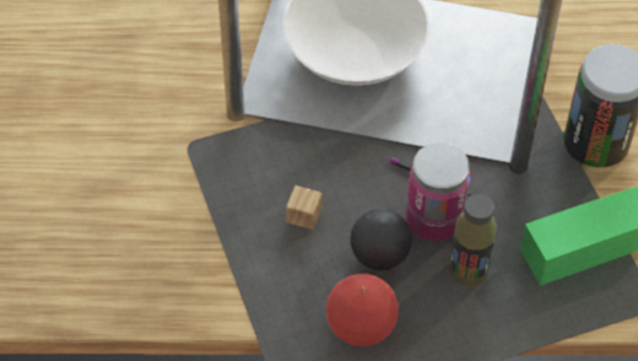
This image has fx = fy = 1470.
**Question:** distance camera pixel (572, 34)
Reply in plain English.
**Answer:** Approximately 1.79 m.

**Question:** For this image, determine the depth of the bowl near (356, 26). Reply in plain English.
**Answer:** The depth is 1.79 m.

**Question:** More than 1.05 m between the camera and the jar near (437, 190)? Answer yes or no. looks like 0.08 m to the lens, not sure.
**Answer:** Yes

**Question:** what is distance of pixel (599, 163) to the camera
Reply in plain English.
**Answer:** It's about 1.67 m away.

